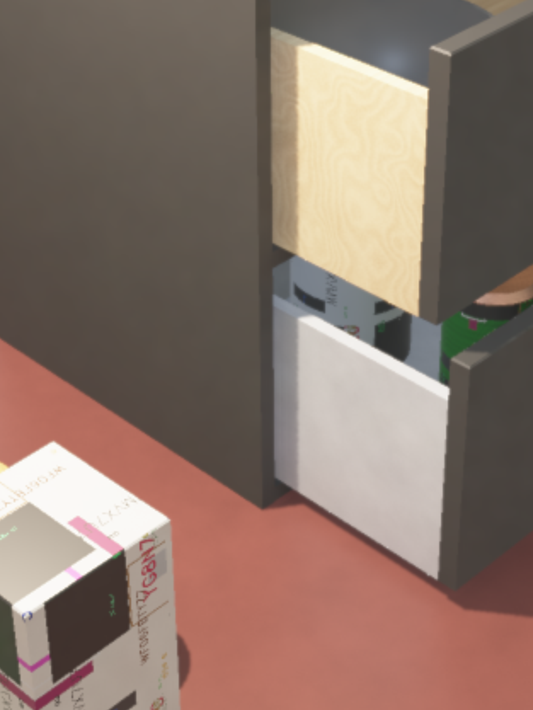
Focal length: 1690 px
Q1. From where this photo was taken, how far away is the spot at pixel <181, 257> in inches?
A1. About 36.6 inches

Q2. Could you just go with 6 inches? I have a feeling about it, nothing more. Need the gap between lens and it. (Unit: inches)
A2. About 36.6 inches

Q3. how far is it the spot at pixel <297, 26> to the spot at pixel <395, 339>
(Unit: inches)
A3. About 7.9 inches

